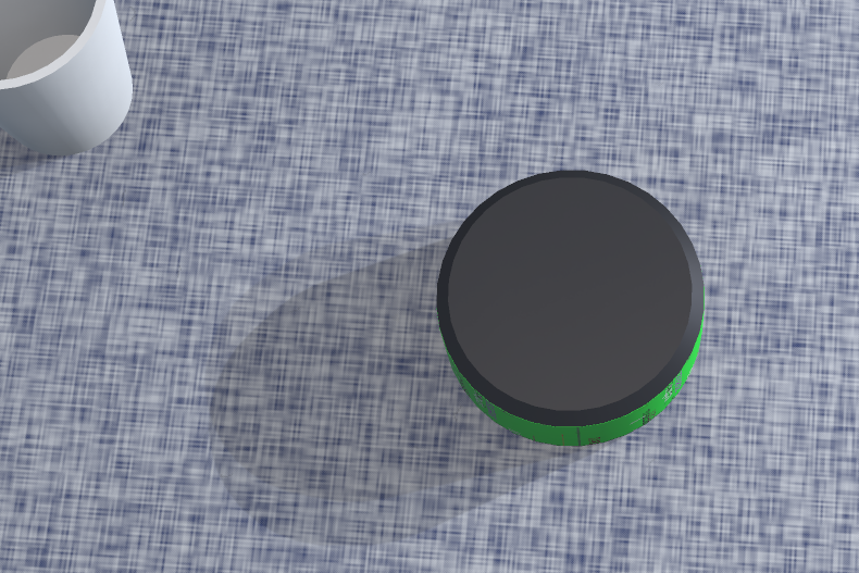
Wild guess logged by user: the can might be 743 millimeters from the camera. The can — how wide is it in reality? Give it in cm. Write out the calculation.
Distance ≈ 70.9 cm
Edges: (437, 307), (704, 307)
Apparent span = 704 - 437 = 267 px
Focal length ≈ 2250 px
Real span = distance · apparent span / focal length = 70.9 · 267 / 2250 = 8.4 cm
